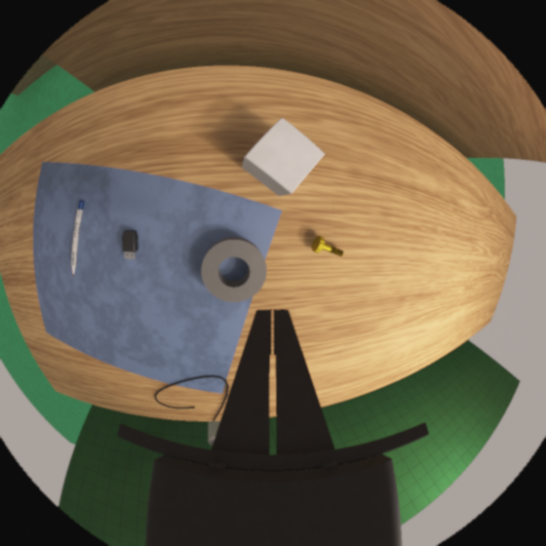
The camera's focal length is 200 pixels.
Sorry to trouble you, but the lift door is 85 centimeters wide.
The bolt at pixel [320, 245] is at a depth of 20 centimeters.
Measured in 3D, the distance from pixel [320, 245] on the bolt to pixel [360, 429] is 55 centimeters.
